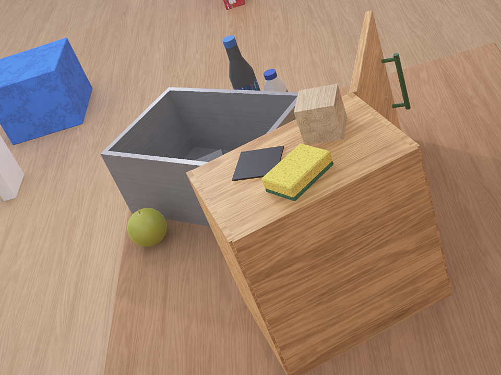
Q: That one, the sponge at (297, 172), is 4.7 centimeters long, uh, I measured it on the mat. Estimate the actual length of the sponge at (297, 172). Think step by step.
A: True size = 4.7 cm (as stated)
No estimate is needed, so the answer is 4.7 cm.
